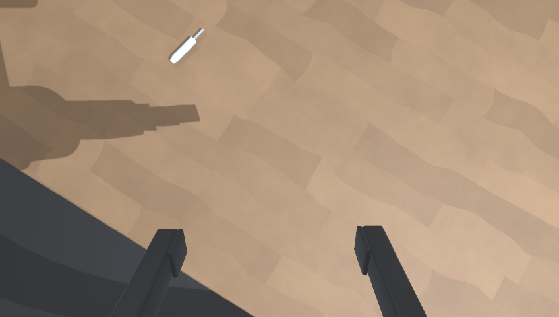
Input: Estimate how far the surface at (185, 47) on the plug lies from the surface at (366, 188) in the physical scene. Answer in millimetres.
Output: Roughly 287 mm.
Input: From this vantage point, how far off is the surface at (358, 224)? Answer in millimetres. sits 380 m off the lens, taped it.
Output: It looks closer to 375 mm, so I'd double-check that 380 m.
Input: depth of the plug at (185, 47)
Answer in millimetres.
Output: Roughly 380 mm.
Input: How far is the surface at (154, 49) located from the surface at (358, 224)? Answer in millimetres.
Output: Roughly 341 mm.
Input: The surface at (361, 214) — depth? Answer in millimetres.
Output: Roughly 376 mm.
